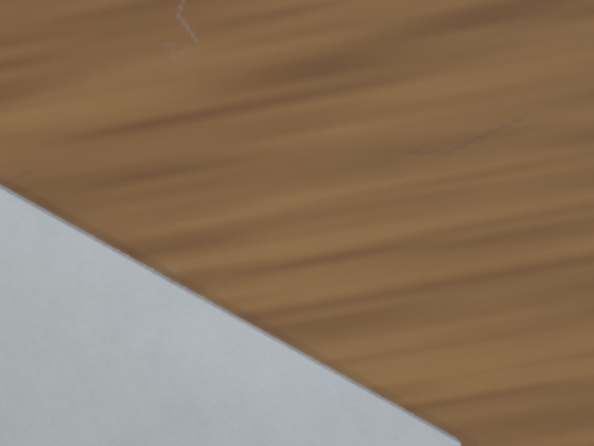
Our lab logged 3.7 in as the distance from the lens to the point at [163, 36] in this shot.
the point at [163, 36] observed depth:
3.7 in
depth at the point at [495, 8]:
3.9 in
